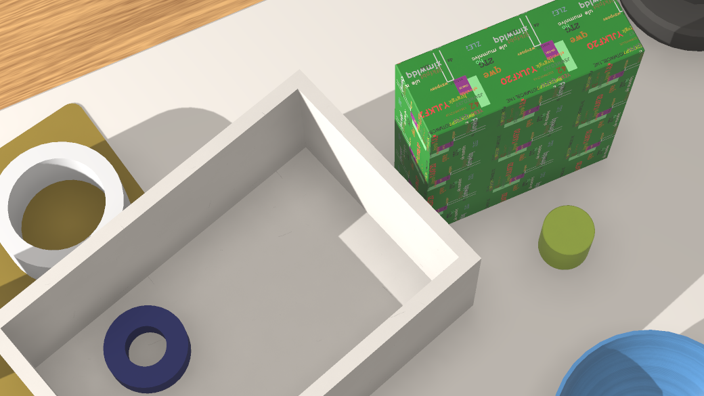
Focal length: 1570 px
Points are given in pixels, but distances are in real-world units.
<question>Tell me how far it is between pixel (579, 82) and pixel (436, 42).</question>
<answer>Approximately 25 cm</answer>
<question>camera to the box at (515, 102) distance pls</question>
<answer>Approximately 107 cm</answer>
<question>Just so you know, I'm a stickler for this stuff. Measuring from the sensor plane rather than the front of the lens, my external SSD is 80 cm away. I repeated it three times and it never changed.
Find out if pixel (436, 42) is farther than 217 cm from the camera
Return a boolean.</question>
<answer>False</answer>
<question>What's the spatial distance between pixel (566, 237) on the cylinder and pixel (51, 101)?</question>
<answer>Approximately 44 cm</answer>
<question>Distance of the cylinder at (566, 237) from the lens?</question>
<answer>Approximately 121 cm</answer>
